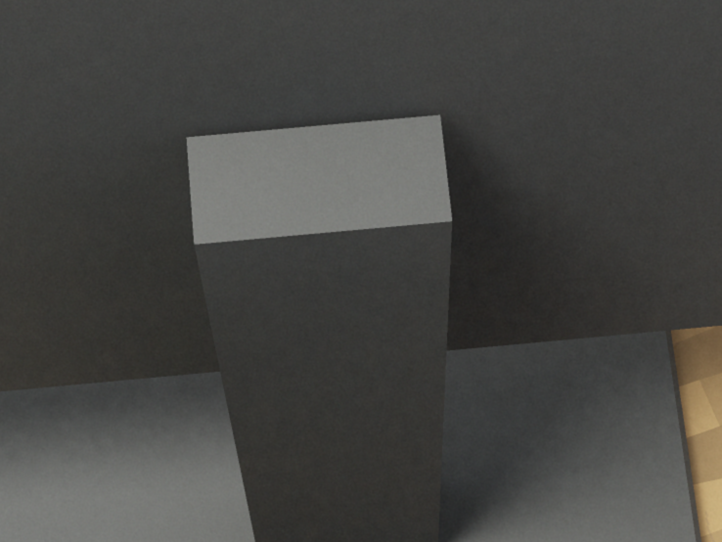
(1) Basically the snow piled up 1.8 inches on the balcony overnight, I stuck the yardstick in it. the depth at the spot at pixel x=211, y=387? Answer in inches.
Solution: 32.1 inches, roughly.
